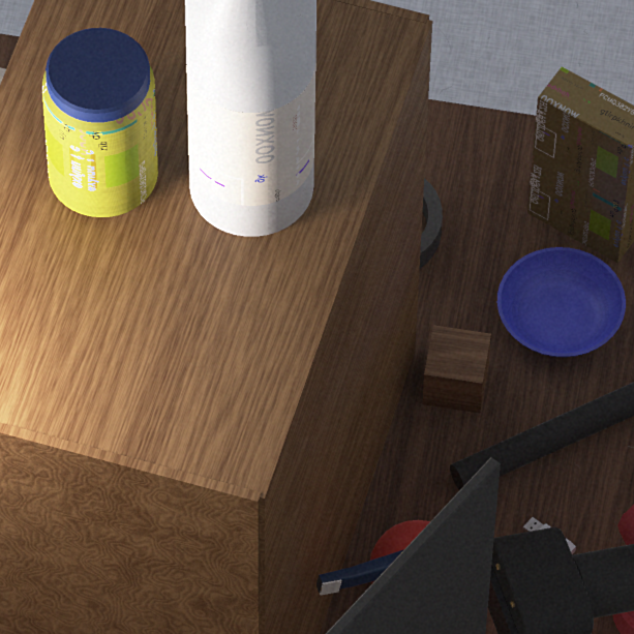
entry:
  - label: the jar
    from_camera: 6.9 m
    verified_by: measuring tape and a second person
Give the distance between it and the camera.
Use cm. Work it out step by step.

Distance from the camera = 690.0 cm (your figure)
There's nothing to calculate: the depth is 690.0 cm.
